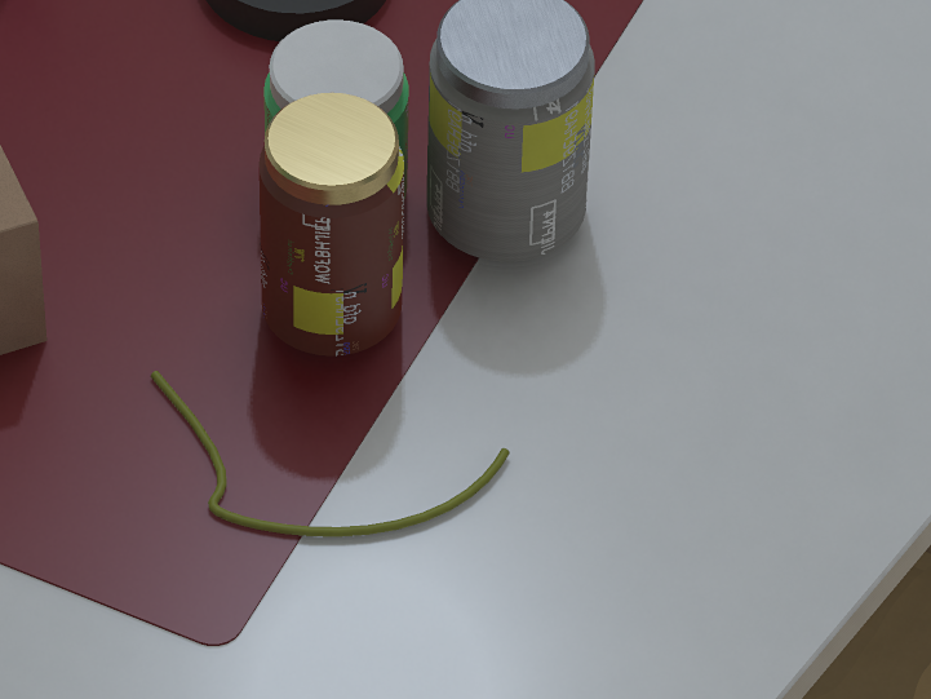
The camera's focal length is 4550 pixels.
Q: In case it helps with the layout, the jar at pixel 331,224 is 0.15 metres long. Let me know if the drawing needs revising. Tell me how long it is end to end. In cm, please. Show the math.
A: Physical span = 15.0 cm (your figure)
No estimate is needed, so the answer is 15.0 cm.
